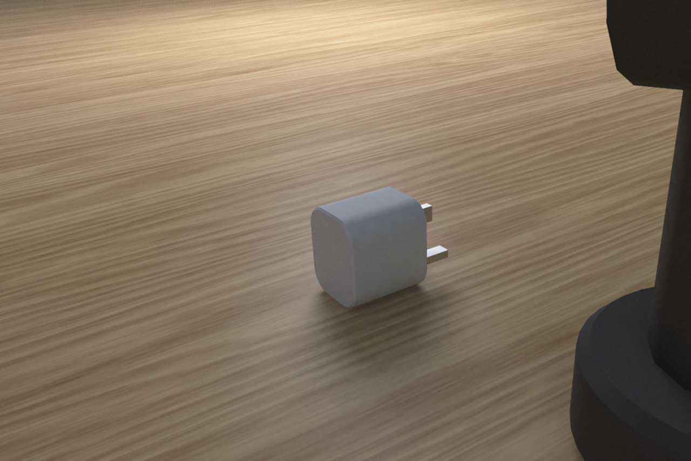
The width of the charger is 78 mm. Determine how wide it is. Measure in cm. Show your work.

True span = 7.8 cm (your figure)
So the width is 7.8 cm.
